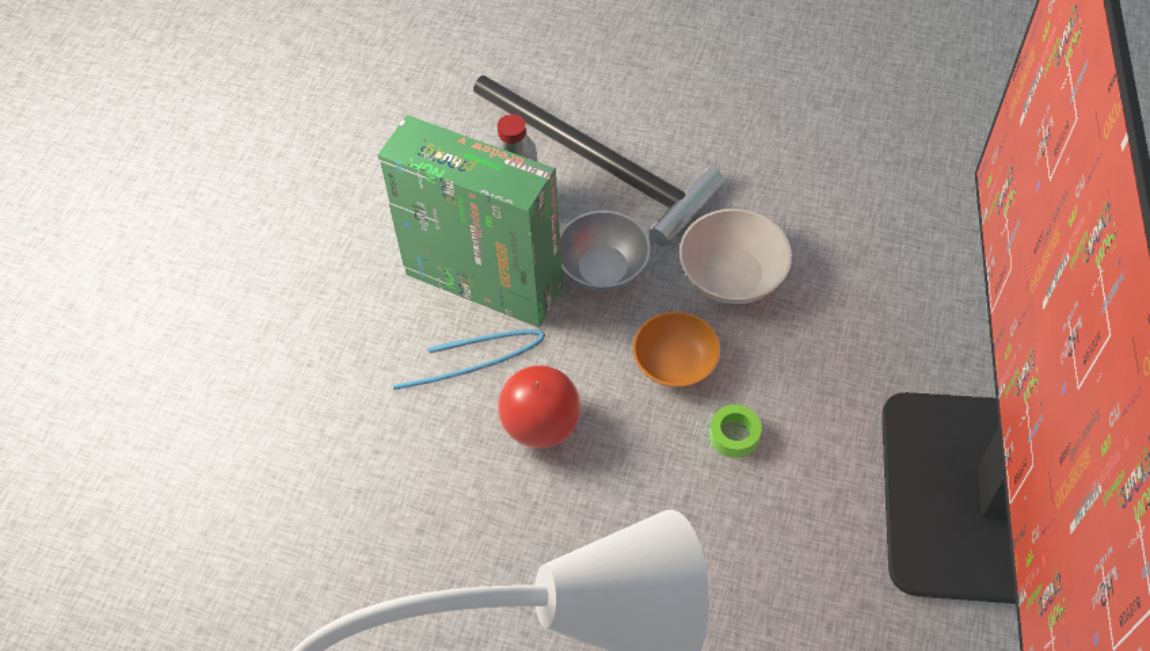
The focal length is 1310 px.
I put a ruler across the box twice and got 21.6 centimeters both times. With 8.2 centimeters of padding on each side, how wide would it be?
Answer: 38 centimeters
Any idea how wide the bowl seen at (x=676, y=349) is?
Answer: 10.1 centimeters
